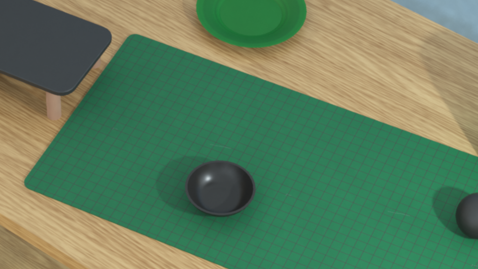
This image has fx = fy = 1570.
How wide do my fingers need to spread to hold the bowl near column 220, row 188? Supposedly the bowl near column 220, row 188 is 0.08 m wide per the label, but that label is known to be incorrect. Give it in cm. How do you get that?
Depth: about 192.1 cm
Edges: (185, 188), (255, 188)
Size in the image = 255 - 185 = 70 px
Actual size = depth * size in the image / focal length = 192.1 * 70 / 1570 = 8.6 cm
